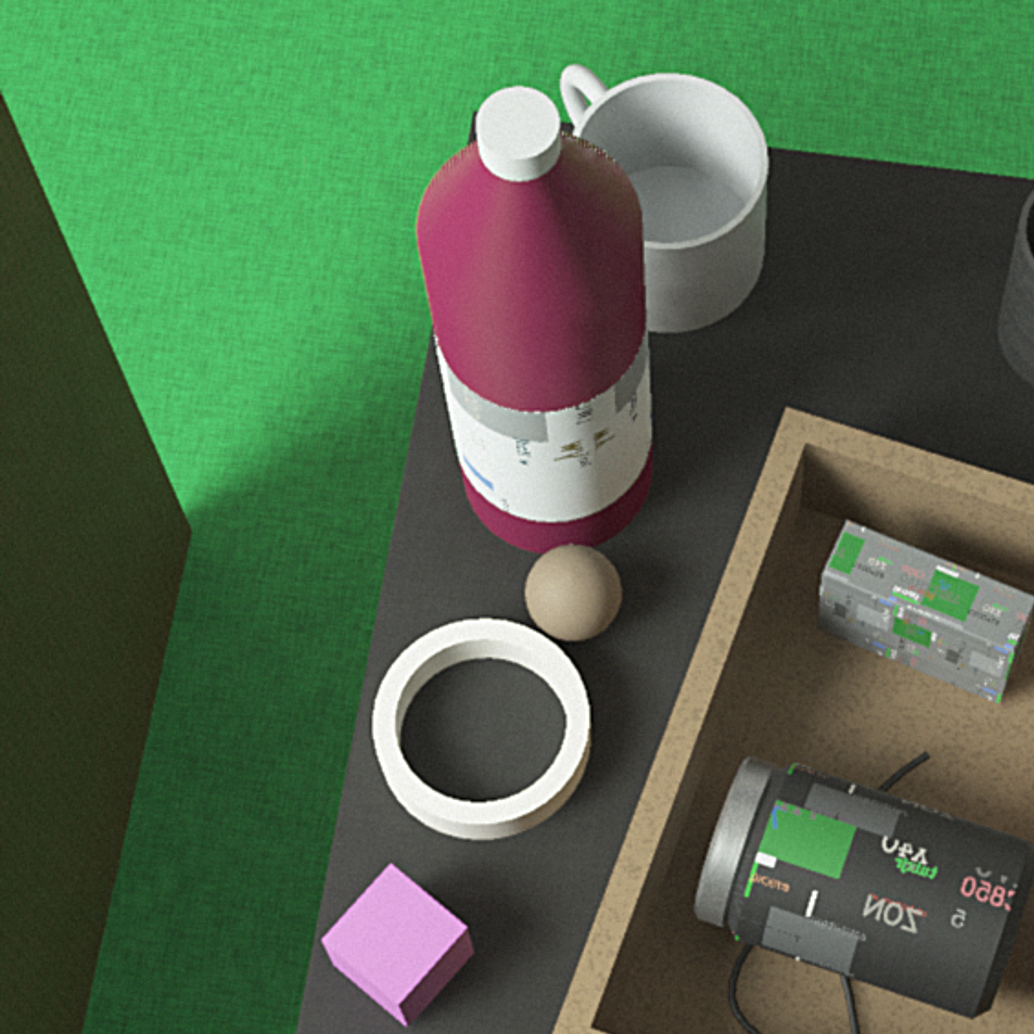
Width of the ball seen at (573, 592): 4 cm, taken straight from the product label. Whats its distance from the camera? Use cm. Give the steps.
True size: about 4.0 cm (from the question)
Edges: (526, 592), (619, 592)
Size in pixels = 619 - 526 = 93 px
Focal length: about 2870 px
Distance from the camera = focal length * true size / size in pixels = 2870 * 4.0 / 93 = 123.4 cm
